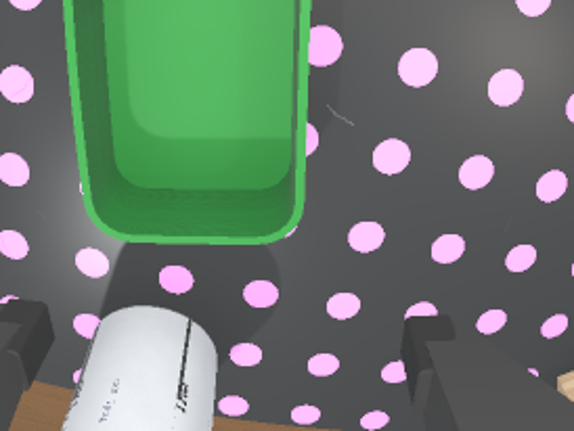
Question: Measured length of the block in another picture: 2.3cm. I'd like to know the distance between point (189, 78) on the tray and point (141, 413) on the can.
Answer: ~15.3cm

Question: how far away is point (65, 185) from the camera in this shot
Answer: ~29.3cm

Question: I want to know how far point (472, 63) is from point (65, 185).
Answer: ~20.9cm

